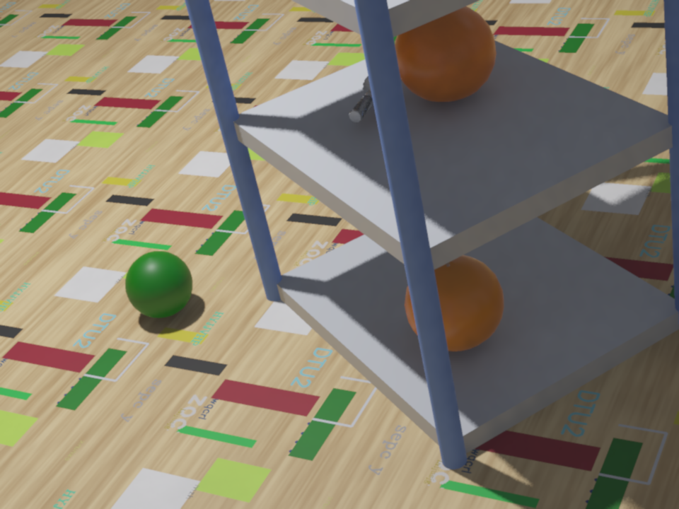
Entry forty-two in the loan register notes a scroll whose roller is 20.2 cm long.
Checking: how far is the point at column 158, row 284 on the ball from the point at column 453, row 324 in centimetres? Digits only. 26.8
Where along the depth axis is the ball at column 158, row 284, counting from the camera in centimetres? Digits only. 96.8
